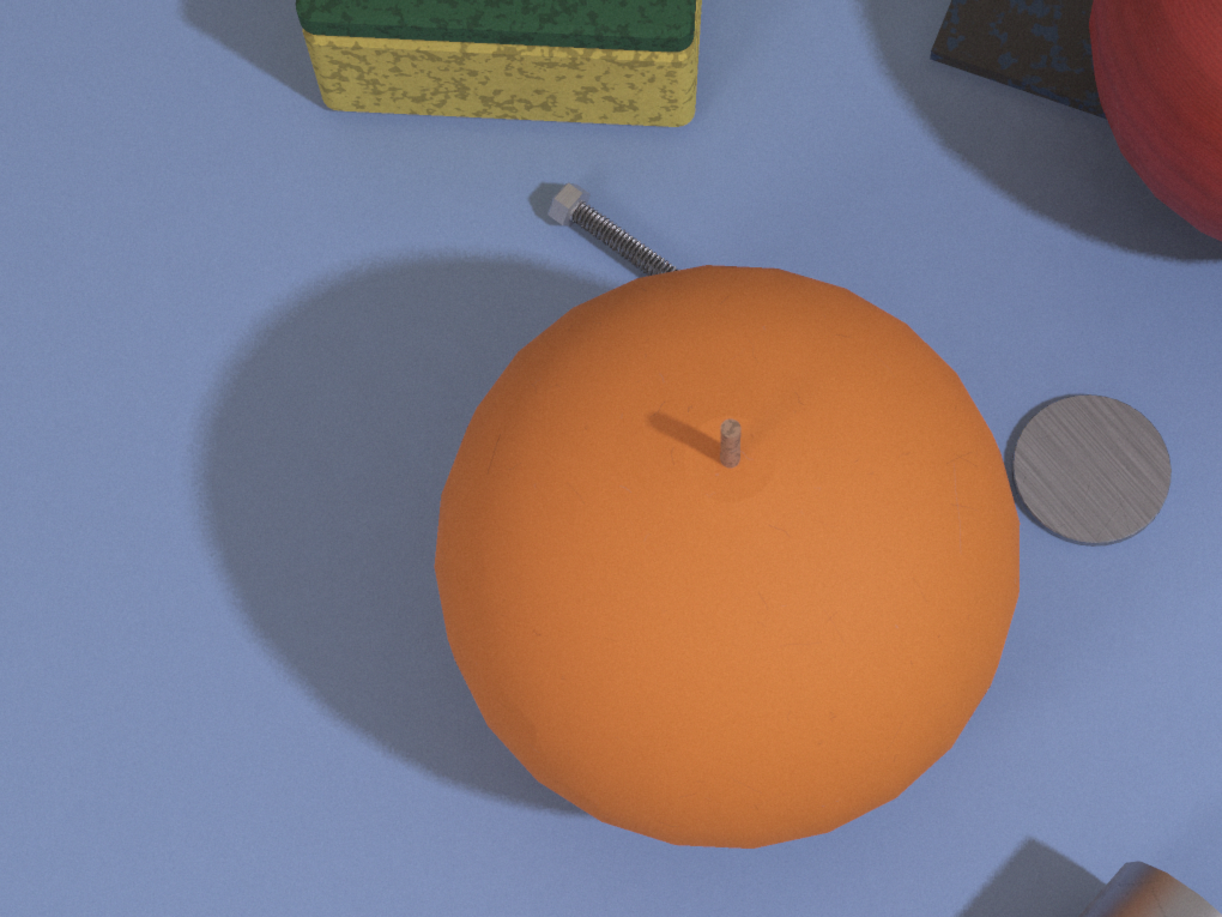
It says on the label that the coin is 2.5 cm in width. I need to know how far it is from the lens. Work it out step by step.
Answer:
Physical size ≈ 2.5 cm (your figure)
Edge pixels: (1020, 434), (1161, 505)
Size in pixels = sqrt((1161 - 1020)^2 + (505 - 434)^2) = 158 px
Focal length ≈ 2490 px
Distance from the camera = focal length * physical size / size in pixels = 2490 * 2.5 / 158 = 39.4 cm
